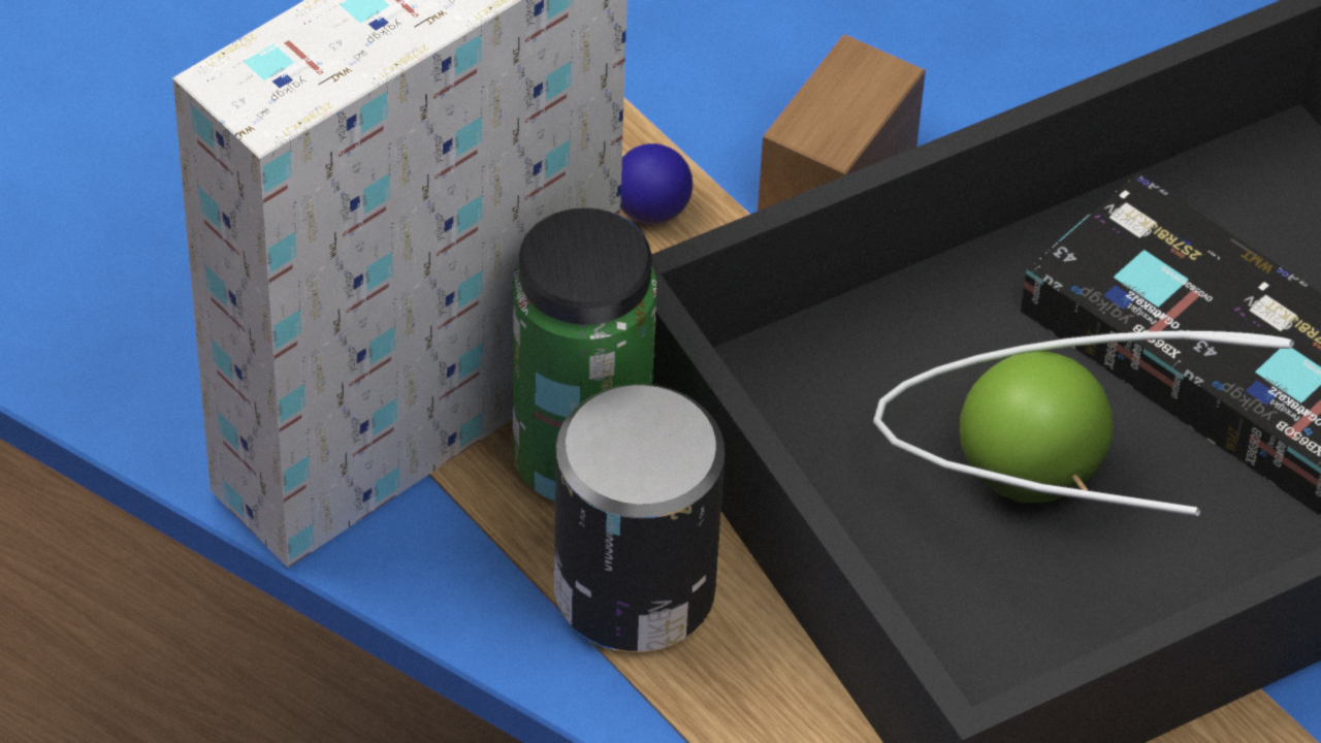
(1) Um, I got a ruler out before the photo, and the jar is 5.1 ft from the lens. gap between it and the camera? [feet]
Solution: Depth: 5.1 ft.
